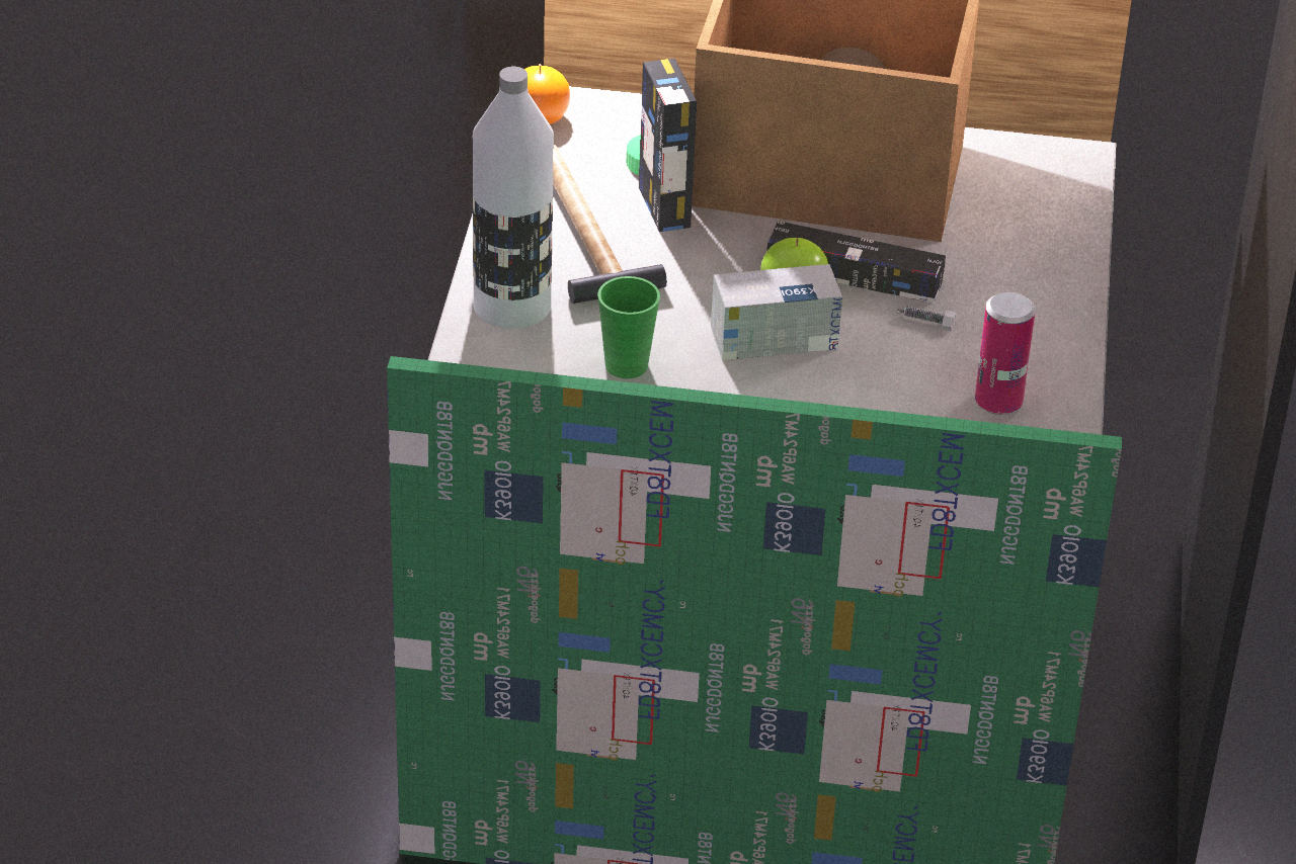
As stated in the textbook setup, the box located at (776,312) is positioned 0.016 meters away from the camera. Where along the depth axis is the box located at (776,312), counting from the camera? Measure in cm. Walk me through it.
0.016 meters can't be right, so I'll go by the picture.
True span ≈ 9.5 cm
Endpoints: (772, 269), (780, 354)
Apparent span = √((780 − 772)² + (354 − 269)²) = 85 px
Focal length ≈ 3260 px
Depth = focal length × true span ÷ apparent span = 3260 × 9.5 ÷ 85 = 364.4 cm
